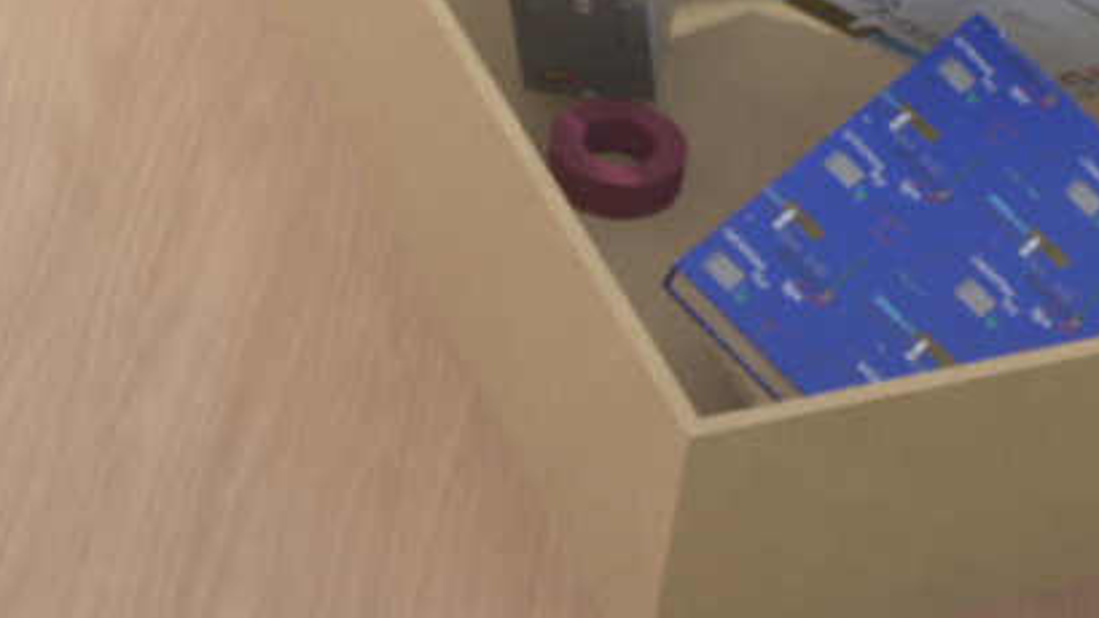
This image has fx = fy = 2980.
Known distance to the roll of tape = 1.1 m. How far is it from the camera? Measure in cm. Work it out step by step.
Distance ≈ 110.0 cm (your figure)
So the depth is 110.0 cm.
